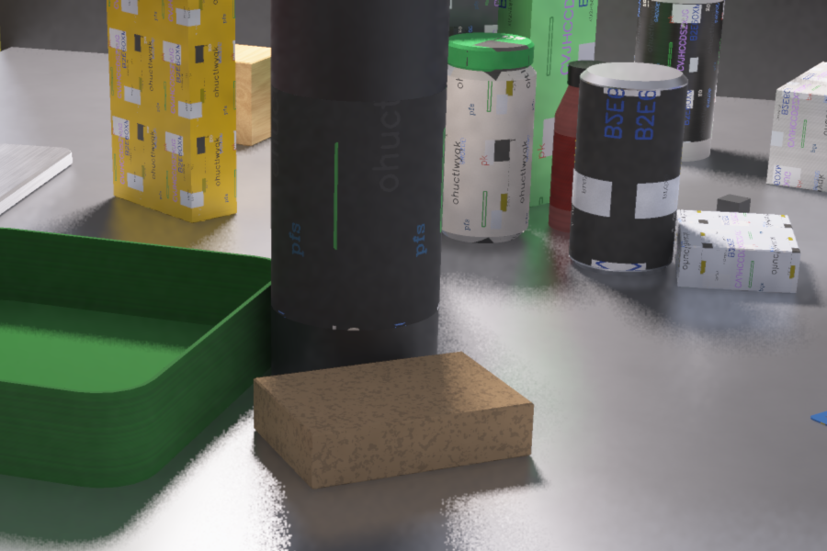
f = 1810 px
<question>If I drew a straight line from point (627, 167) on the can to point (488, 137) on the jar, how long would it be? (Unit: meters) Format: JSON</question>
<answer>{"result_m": 0.103}</answer>
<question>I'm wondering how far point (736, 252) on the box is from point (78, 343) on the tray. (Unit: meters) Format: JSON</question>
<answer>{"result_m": 0.402}</answer>
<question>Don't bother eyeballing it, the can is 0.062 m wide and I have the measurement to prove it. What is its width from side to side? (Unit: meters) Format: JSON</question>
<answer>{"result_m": 0.062}</answer>
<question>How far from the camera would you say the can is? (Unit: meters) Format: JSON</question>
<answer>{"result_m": 1.065}</answer>
